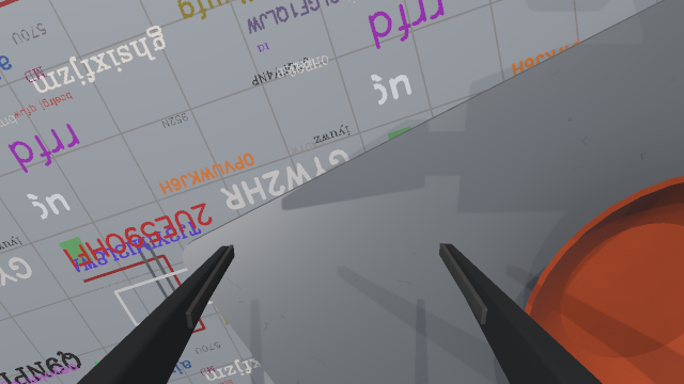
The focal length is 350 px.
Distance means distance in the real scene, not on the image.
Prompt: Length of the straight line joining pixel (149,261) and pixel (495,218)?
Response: 17.4cm

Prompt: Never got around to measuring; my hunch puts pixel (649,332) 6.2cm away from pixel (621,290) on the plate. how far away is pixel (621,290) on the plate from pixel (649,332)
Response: 3.5cm

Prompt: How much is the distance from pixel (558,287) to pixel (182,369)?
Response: 20.8cm

